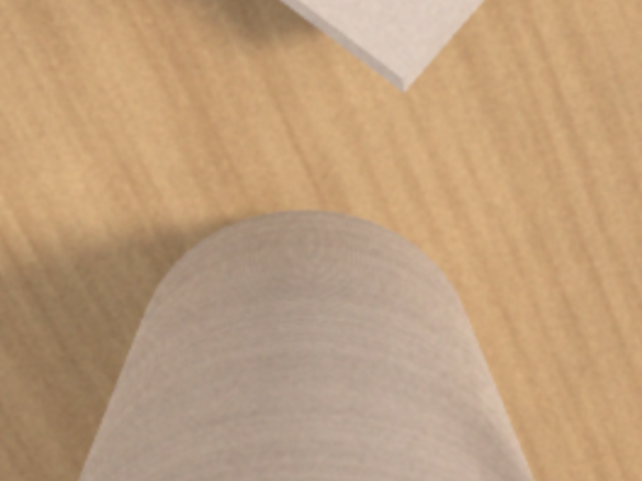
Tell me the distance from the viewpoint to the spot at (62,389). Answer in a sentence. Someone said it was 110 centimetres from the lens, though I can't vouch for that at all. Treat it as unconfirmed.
The spot at (62,389) has a depth from the camera of 20.1 centimetres.
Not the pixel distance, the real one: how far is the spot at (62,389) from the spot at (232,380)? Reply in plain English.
Straight-line distance, the spot at (62,389) to the spot at (232,380): 6.2 centimetres.
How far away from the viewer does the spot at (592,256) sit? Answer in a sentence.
Relative to the camera, the spot at (592,256) sits at a depth of 19.3 centimetres.
